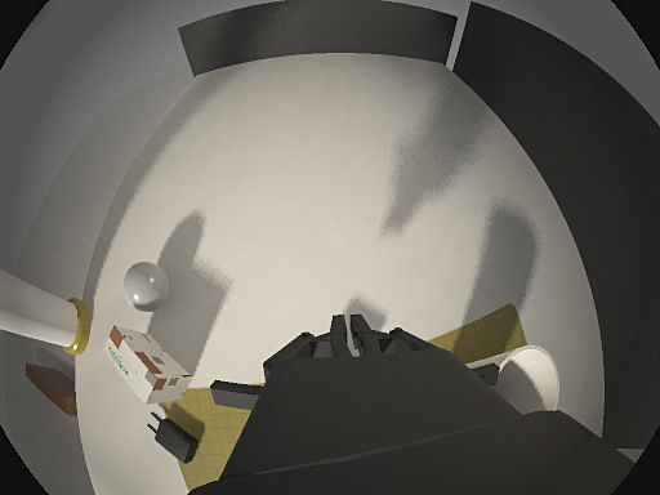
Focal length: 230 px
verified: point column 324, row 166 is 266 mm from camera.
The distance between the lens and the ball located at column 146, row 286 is 157 mm.
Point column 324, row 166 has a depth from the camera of 266 mm.
